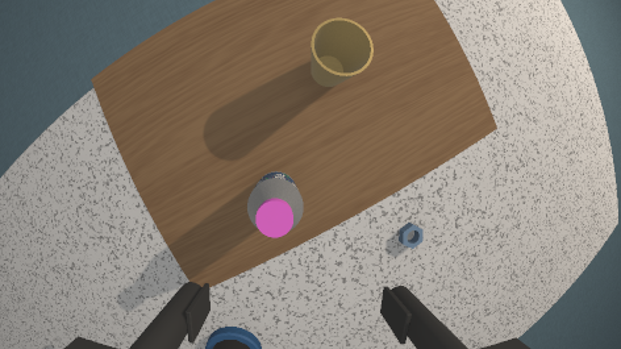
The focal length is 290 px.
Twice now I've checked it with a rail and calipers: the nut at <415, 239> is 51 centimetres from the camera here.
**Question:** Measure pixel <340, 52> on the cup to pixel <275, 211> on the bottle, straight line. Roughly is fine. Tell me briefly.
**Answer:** Straight line: 30 centimetres.

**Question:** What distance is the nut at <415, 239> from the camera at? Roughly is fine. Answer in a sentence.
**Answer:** That's 51 centimetres.

